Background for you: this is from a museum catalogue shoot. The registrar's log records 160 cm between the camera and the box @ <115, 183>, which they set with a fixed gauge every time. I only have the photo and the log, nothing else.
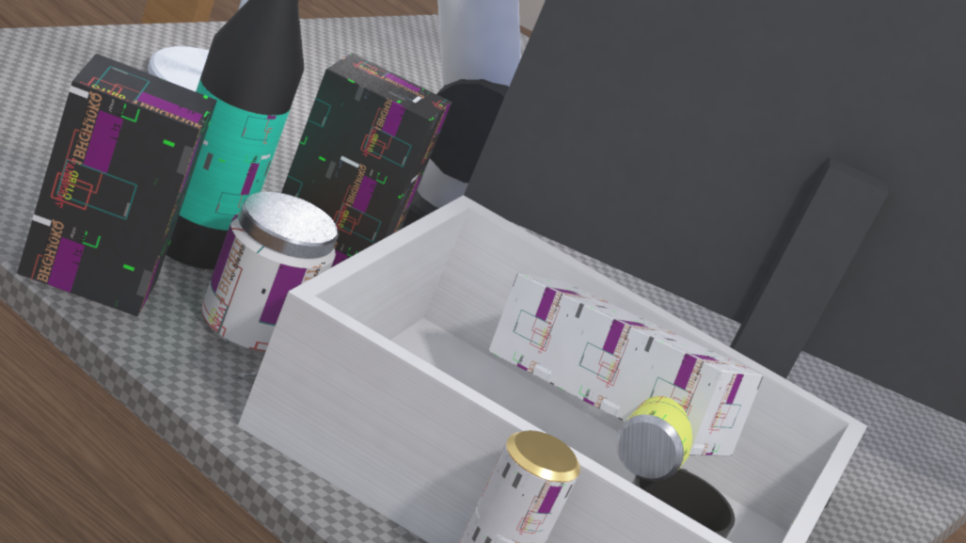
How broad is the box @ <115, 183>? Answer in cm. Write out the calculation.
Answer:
Depth = 160.0 cm (as stated)
Edge pixels: (48, 162), (181, 206)
Size in pixels = sqrt((181 - 48)^2 + (206 - 162)^2) = 140 px
Focal length ≈ 1610 px
Physical size = depth * size in pixels / focal length = 160.0 * 140 / 1610 = 13.9 cm
